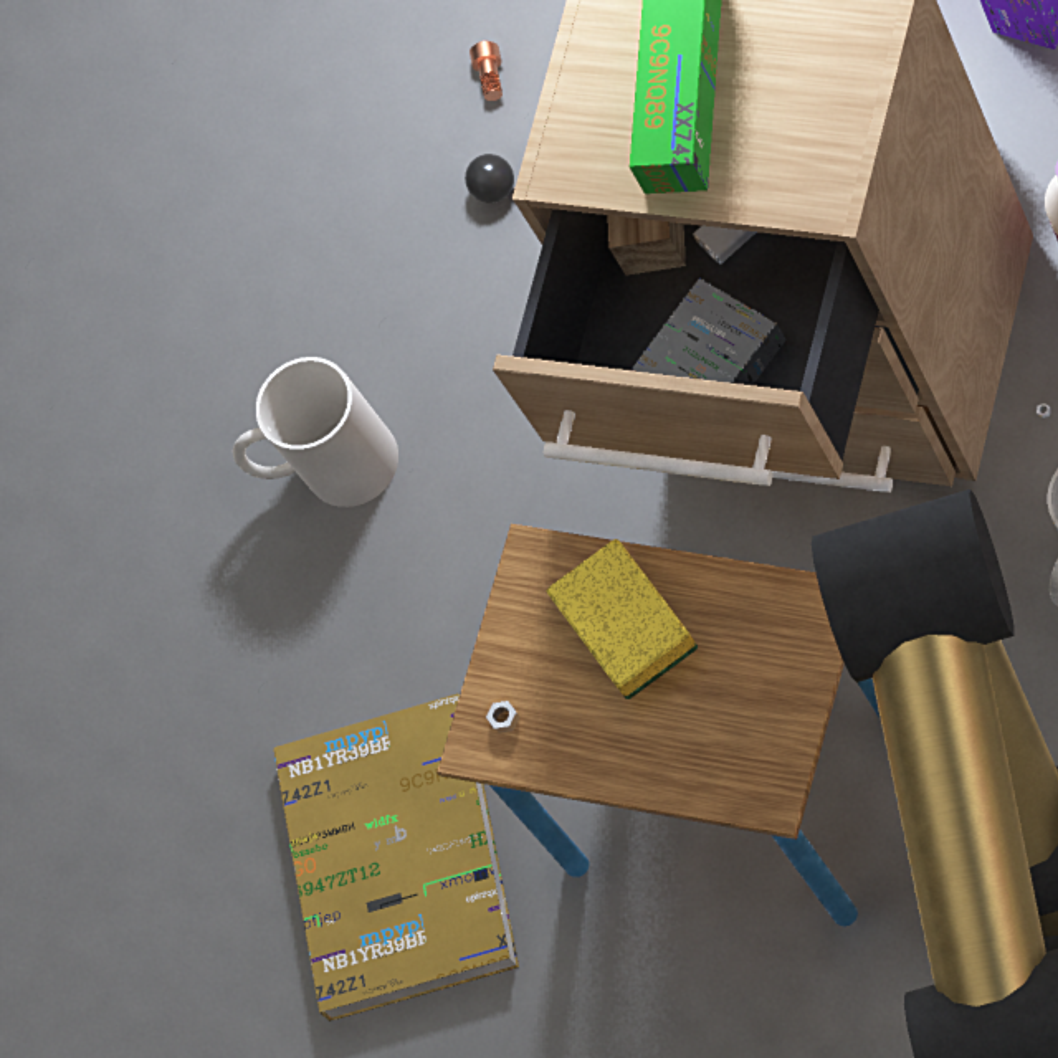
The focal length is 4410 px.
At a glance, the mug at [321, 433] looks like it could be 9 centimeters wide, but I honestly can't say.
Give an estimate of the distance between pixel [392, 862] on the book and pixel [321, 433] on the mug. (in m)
0.39 m
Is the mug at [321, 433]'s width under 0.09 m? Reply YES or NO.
NO
